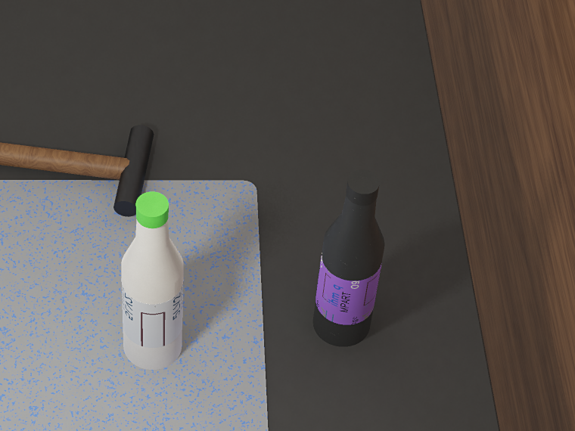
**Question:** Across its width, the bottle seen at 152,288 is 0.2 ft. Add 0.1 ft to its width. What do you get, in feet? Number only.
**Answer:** 0.3

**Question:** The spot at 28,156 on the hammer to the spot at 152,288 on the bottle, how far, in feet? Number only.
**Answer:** 1.1

